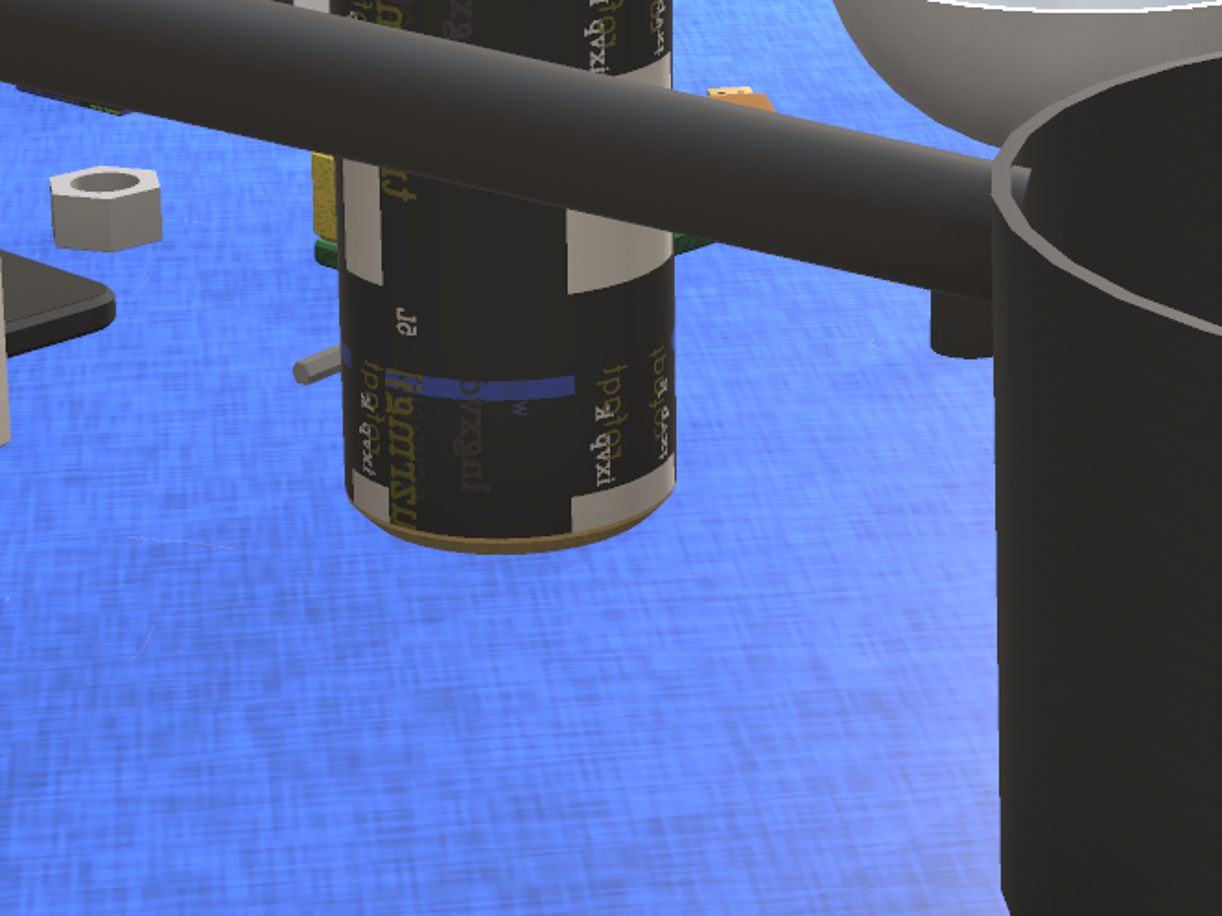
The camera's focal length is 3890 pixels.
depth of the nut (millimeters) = 934
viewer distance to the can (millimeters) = 733
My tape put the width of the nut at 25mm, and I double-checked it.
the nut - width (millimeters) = 25
